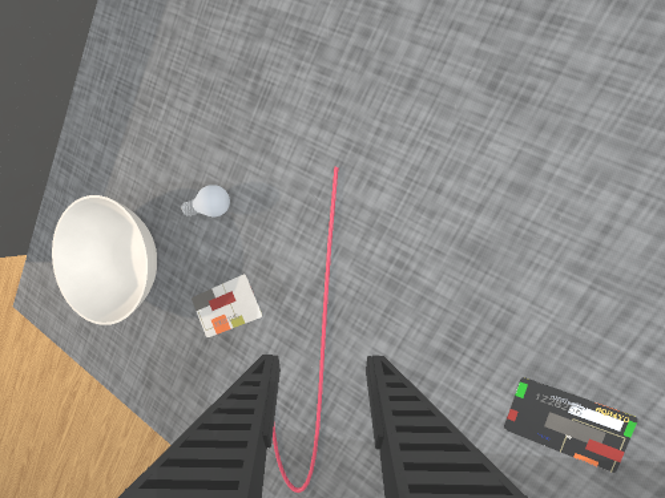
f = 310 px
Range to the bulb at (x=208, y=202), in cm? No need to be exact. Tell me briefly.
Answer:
Depth: 32 cm.
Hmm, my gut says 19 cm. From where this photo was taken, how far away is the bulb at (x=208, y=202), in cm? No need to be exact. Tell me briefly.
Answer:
About 32 cm from the camera.
